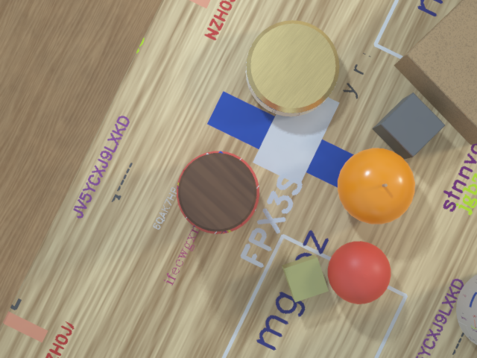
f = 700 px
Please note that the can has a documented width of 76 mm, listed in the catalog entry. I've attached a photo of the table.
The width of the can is 76 mm.
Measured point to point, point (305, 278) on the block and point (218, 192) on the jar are 121 mm apart.
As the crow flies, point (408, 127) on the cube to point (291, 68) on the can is 107 mm.
